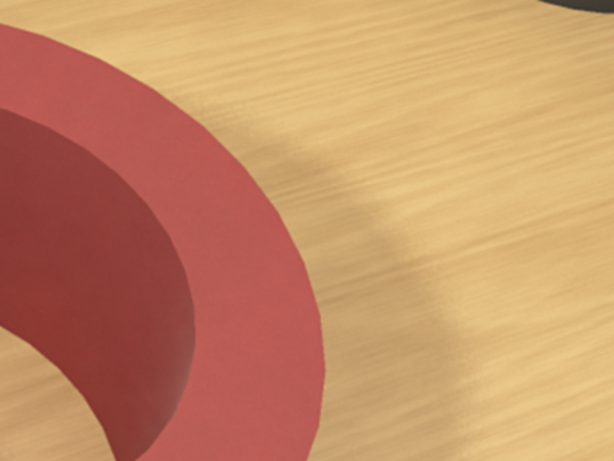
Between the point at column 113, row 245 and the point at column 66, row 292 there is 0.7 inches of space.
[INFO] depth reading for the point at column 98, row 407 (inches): 11.9
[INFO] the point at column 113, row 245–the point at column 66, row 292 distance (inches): 0.7
